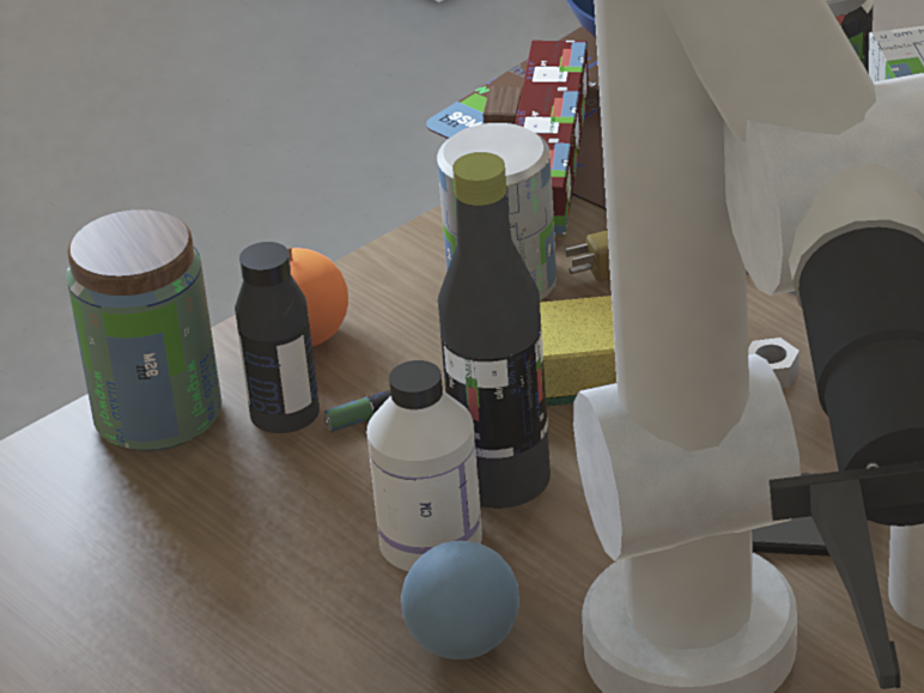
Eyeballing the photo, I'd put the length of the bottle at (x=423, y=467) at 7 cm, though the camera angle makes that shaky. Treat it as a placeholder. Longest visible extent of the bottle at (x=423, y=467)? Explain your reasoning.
Depth ~ 155.0 cm
Opposite edges: (413, 360), (431, 547)
Size in the image = sqrt((431 - 413)**2 + (547 - 360)**2) = 188 px
Focal length ~ 2660 px
Physical size = depth * size in the image / focal length = 155.0 * 188 / 2660 = 11.0 cm
